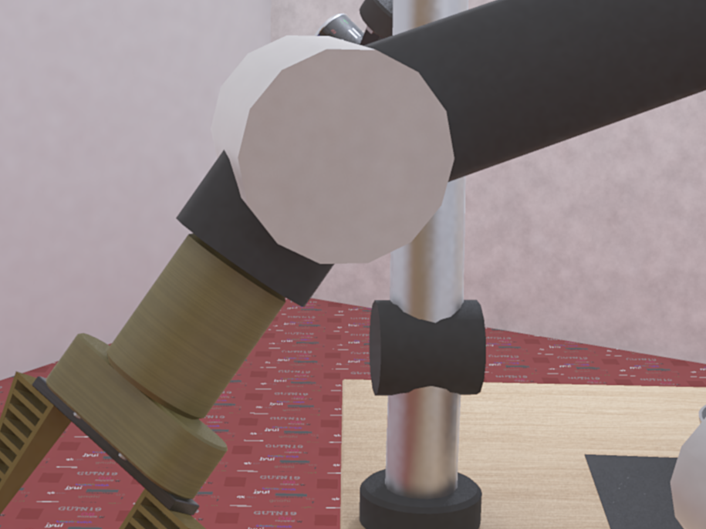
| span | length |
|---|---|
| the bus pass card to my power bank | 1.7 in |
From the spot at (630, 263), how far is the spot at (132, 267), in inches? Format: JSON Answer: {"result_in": 56.6}
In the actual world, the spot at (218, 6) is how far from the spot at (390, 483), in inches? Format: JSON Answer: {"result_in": 126.2}
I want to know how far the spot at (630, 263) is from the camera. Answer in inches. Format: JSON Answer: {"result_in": 156}
